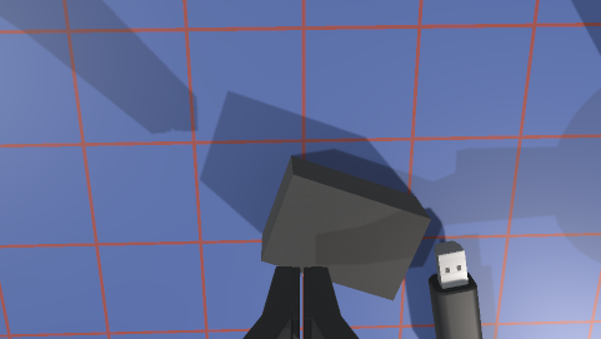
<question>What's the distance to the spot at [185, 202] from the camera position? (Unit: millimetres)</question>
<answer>Approximately 170 mm.</answer>
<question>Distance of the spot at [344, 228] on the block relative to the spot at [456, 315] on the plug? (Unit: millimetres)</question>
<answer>Approximately 49 mm.</answer>
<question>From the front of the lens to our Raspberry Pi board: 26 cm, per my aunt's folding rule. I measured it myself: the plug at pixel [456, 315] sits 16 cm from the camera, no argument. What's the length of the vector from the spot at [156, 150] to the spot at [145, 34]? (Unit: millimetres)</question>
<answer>Approximately 31 mm.</answer>
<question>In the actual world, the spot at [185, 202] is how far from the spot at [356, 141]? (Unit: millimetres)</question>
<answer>Approximately 51 mm.</answer>
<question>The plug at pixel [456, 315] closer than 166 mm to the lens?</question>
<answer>Yes.</answer>
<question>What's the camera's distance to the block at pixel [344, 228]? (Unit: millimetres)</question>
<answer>Approximately 144 mm.</answer>
